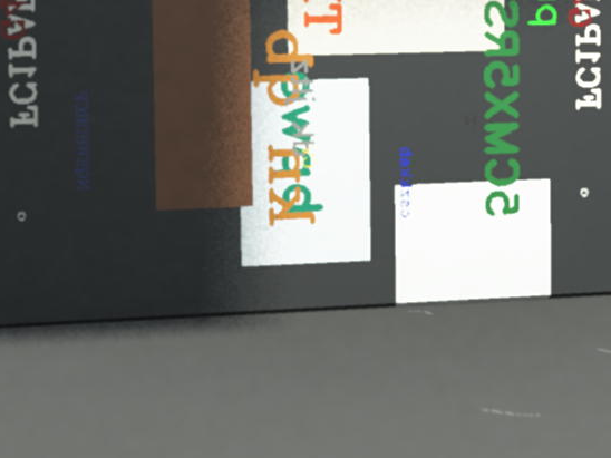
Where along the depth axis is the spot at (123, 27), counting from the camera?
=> 38.2 cm
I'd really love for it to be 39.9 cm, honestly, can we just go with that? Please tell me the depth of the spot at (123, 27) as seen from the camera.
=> 38.2 cm
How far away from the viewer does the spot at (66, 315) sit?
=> 38.4 cm
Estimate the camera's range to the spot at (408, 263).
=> 39.9 cm
